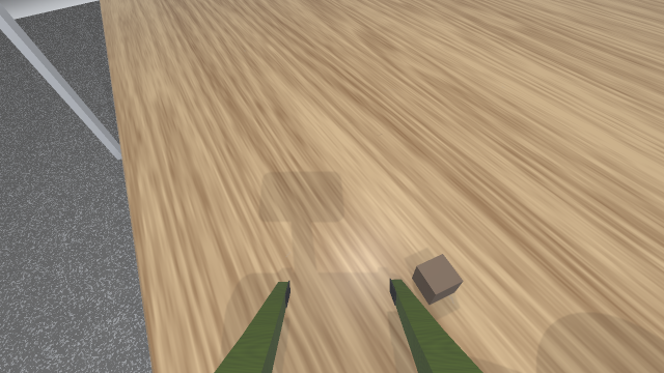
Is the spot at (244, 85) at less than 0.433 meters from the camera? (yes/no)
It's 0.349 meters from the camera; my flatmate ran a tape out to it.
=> Yes
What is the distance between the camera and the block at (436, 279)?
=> 0.17 meters.
